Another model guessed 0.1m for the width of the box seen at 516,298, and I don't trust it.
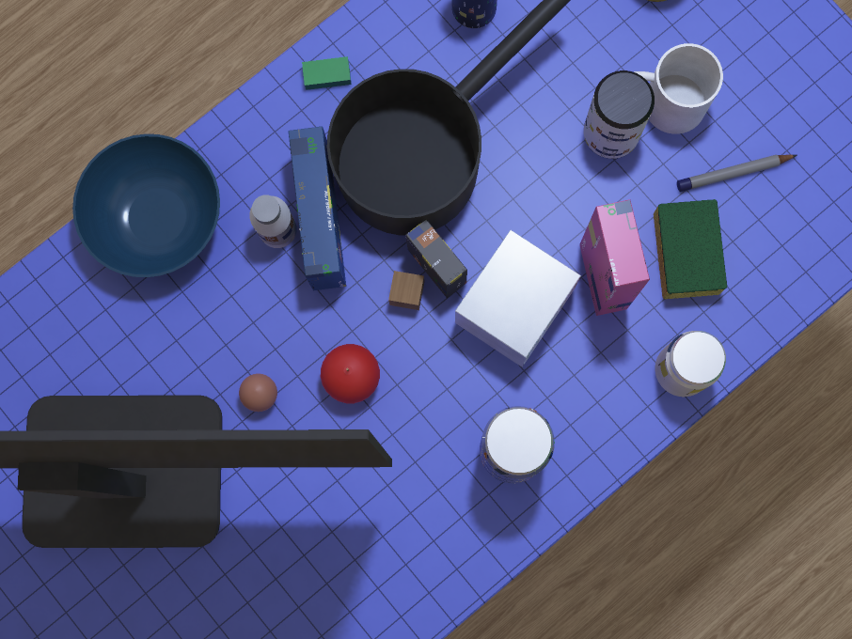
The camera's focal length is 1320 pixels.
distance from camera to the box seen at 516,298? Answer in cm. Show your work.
Physical size: about 9.3 cm
Opposite edges: (480, 274), (552, 321)
Size in pixels = sqrt((552 - 480)^2 + (321 - 274)^2) = 86 px
Distance from the camera = focal length * physical size / size in pixels = 1320 * 9.3 / 86 = 142.7 cm
